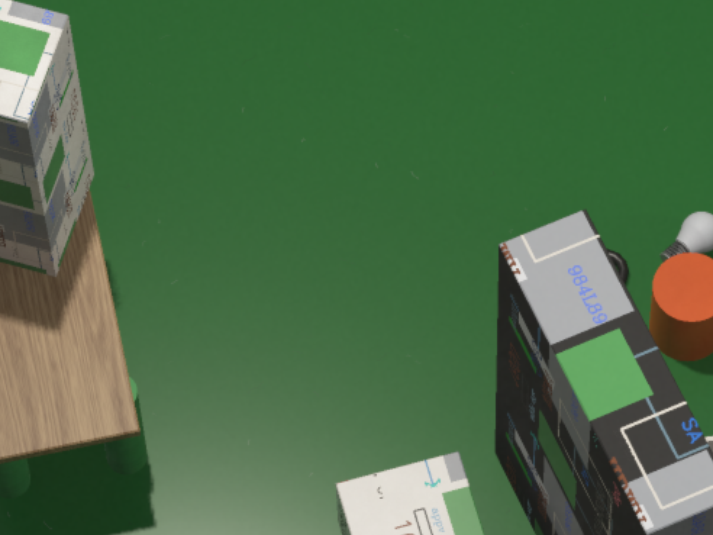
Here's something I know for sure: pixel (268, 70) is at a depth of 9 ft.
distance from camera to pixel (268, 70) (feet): 9
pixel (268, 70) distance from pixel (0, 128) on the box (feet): 1
